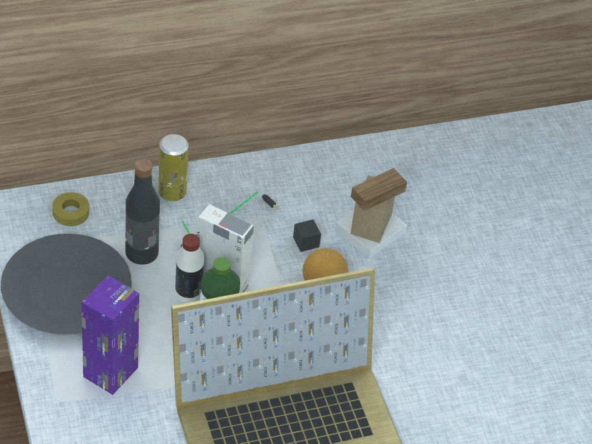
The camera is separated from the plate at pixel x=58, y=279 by 10 feet.
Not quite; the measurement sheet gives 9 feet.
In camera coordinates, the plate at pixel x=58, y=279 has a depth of 9 feet.
